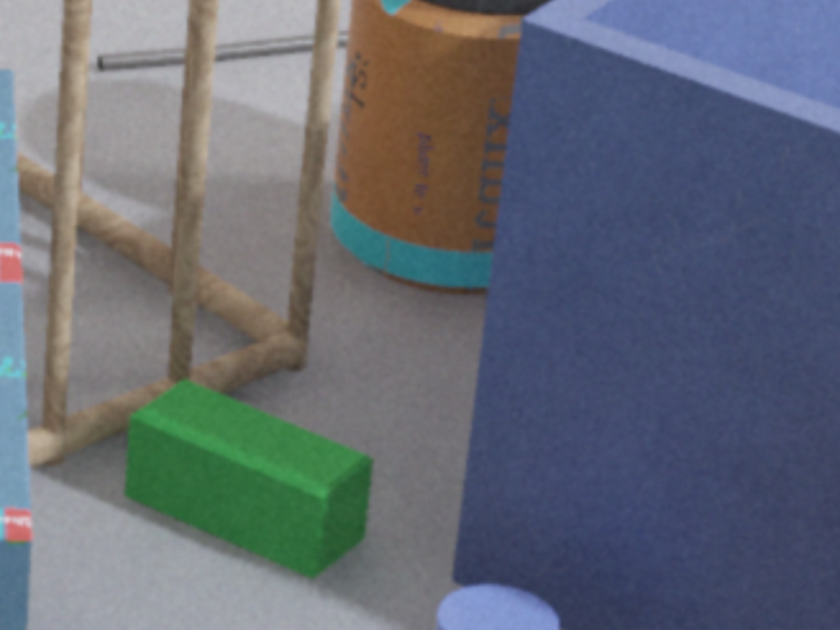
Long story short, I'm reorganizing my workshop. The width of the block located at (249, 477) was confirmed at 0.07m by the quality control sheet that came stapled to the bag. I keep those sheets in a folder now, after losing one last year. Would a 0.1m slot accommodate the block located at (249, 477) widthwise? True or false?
true
